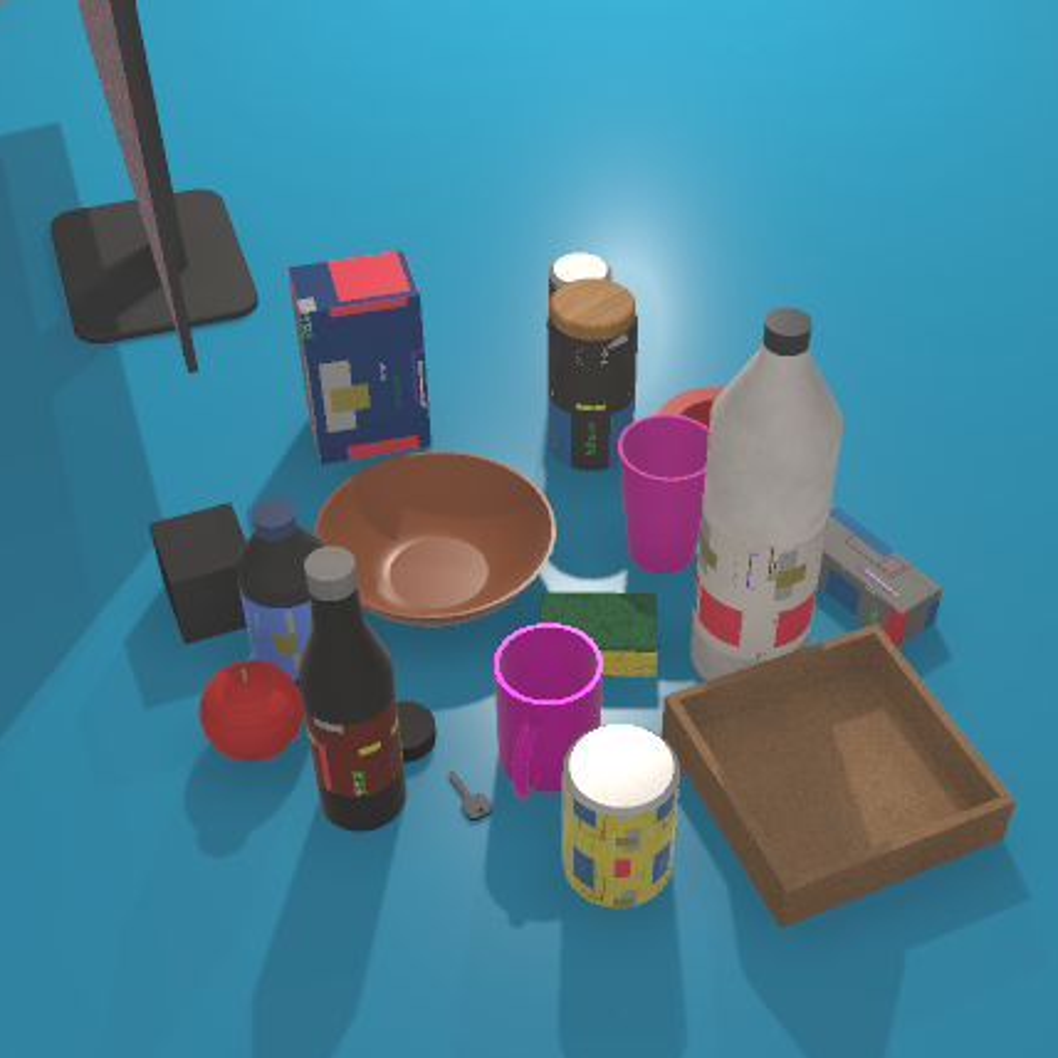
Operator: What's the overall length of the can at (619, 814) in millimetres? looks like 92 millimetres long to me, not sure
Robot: Somewhere around 123 millimetres.
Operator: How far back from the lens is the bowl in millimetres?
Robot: Maybe 1312 millimetres.
